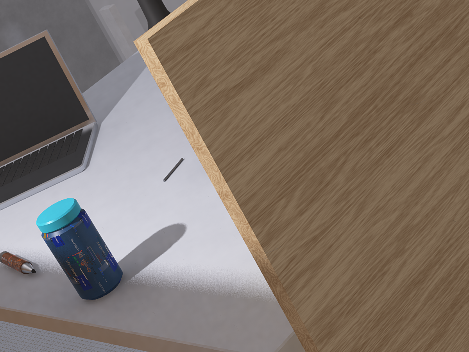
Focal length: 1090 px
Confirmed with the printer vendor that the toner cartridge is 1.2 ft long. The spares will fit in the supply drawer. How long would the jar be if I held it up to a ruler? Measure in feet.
The longest visible dimension of the jar is 0.4 ft.
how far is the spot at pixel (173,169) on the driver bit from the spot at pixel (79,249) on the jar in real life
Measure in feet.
The direct distance between the spot at pixel (79,249) on the jar and the spot at pixel (173,169) on the driver bit works out to 1.1 ft.
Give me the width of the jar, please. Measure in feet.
Measured across, the jar comes to 0.2 ft.
